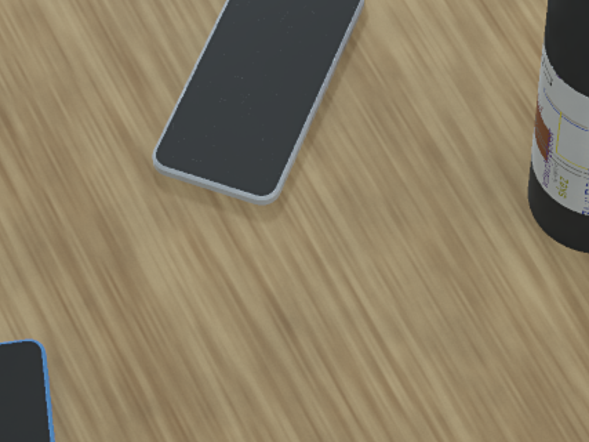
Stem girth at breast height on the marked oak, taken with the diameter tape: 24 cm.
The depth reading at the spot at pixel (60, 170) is 145 cm.
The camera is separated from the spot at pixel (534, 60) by 149 cm.
